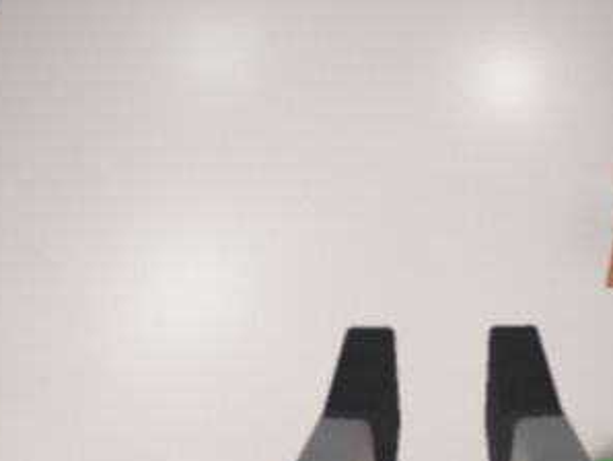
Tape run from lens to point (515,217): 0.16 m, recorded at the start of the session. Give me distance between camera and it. 0.16 m
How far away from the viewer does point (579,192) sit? 0.152 m
